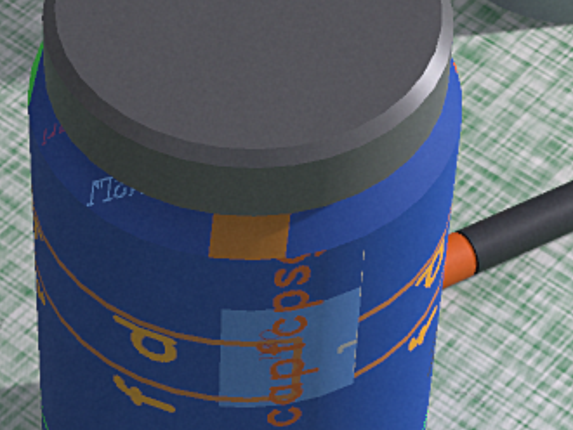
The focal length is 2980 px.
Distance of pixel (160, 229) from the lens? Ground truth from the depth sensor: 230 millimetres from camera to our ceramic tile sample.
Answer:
457 millimetres
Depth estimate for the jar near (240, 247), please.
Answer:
456 millimetres
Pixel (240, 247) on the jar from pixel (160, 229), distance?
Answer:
13 millimetres
